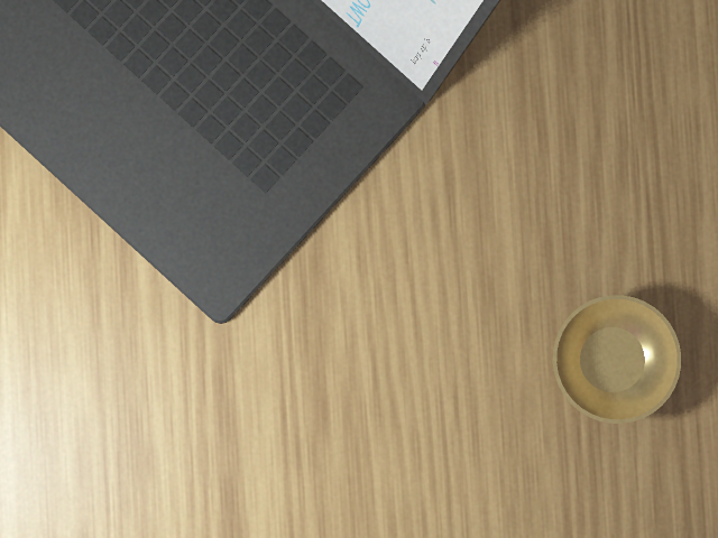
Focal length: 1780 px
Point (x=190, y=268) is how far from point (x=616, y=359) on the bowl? 0.33 meters
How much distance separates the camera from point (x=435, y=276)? 1.37 meters
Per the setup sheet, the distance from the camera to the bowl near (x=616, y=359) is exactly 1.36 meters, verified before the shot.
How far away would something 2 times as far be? 2.72 meters
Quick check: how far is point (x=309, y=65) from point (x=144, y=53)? 0.13 meters
